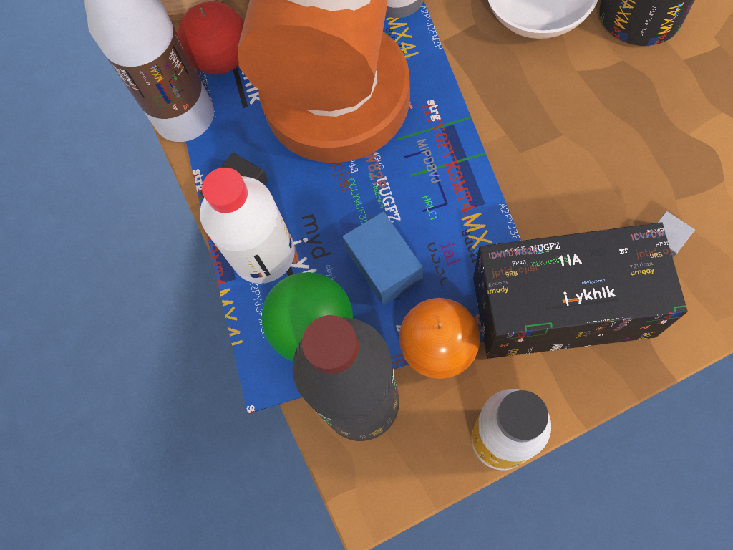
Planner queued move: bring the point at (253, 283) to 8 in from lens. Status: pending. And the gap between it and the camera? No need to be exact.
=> Its depth is about 24 in.
